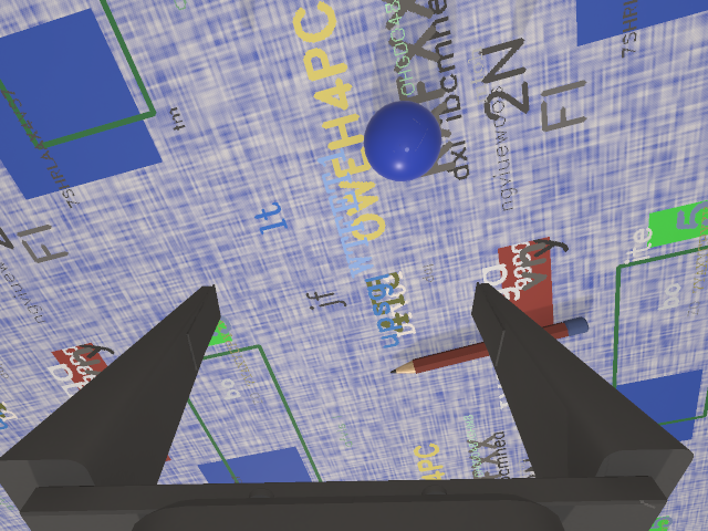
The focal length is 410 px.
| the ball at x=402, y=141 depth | 16.1cm |
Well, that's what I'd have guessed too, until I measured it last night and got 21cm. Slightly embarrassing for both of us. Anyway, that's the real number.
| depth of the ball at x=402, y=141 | 21cm |
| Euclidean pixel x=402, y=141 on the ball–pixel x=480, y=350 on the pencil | 18cm |
